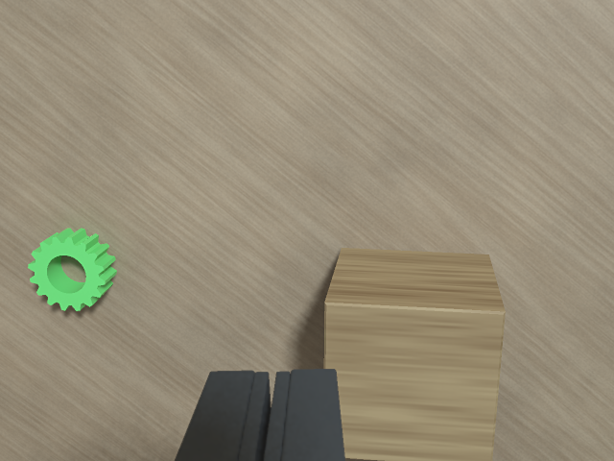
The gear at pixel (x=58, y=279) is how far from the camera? 27.6 centimeters.
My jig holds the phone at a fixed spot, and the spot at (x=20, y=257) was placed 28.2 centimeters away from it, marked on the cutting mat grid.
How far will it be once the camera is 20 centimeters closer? 8.2 centimeters.
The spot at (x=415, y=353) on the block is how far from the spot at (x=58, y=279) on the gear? 13.8 centimeters.
